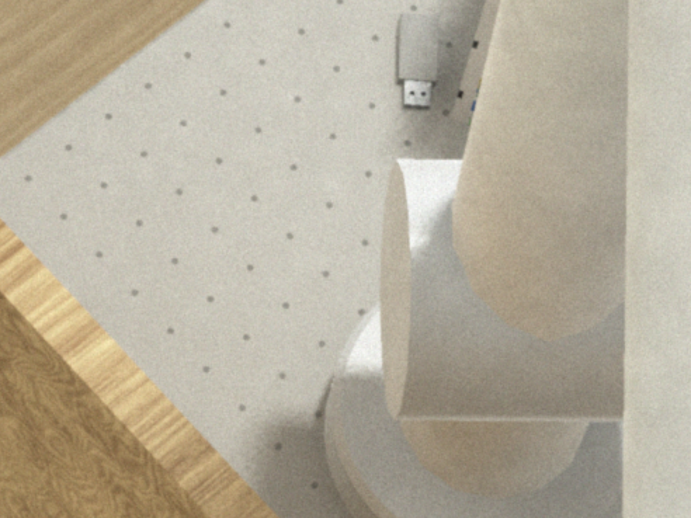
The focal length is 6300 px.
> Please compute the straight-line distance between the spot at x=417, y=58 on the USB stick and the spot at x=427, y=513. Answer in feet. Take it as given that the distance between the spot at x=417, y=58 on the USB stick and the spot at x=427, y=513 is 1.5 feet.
1.5 feet
